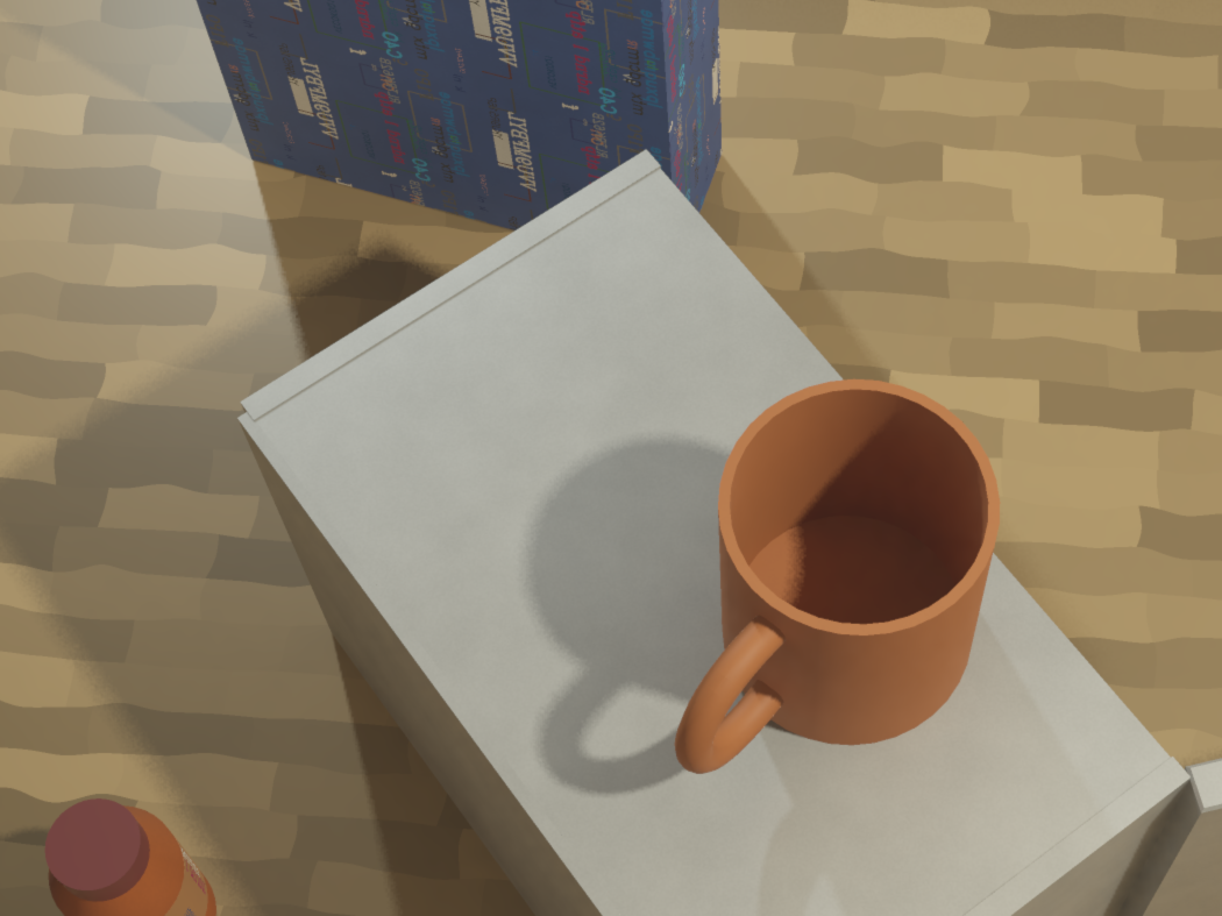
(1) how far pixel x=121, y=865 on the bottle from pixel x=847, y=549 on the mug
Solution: About 25.4 cm.
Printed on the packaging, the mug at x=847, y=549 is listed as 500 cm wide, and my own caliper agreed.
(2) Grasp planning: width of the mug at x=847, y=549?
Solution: I think there's been a mix-up: it looks like 6.8 cm, not 500 cm.
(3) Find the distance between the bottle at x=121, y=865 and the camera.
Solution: About 73.9 cm.
